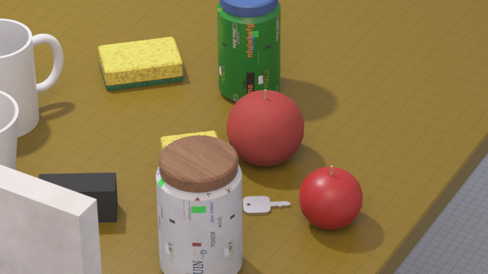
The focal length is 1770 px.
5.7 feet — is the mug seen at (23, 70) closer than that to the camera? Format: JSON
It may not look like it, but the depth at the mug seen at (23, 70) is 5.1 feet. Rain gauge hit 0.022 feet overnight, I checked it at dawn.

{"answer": true}

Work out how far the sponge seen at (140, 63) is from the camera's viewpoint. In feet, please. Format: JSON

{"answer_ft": 5.4}

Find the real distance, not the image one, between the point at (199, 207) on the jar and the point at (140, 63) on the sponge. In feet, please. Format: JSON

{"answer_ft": 1}

